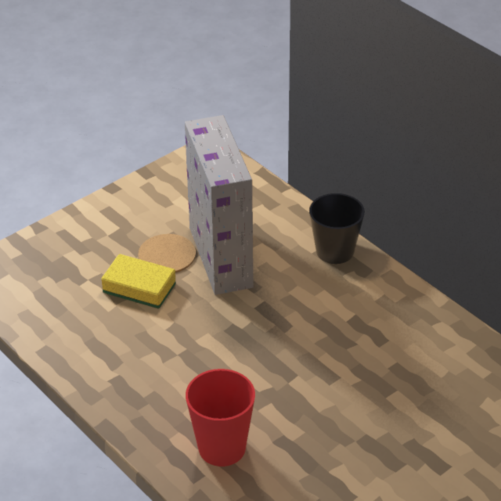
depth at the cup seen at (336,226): 2.11 meters.
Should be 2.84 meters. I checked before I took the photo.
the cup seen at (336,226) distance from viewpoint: 2.84 meters.
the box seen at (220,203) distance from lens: 2.6 meters.
